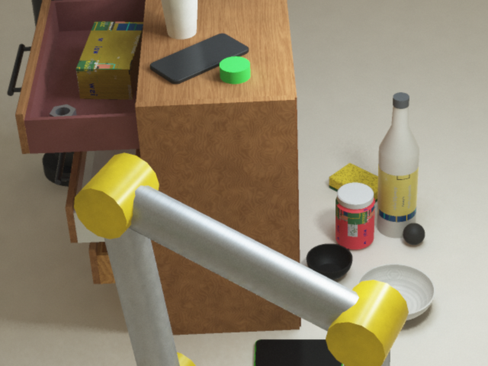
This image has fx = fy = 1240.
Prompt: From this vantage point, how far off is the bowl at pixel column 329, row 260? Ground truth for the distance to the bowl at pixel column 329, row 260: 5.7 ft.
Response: 5.7 ft

